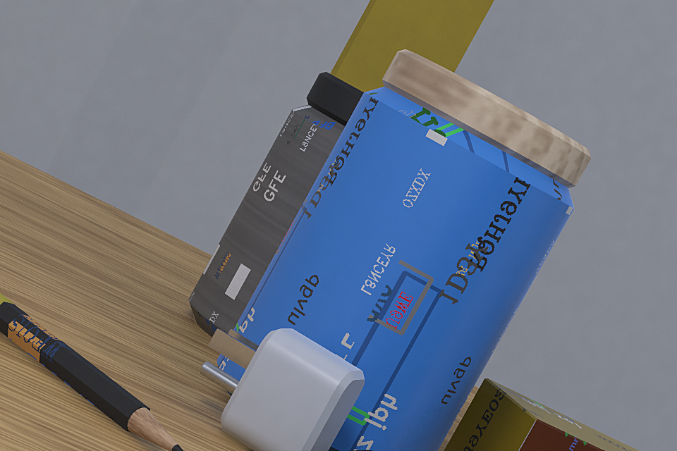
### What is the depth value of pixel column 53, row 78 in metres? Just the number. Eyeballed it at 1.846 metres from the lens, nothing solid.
4.11

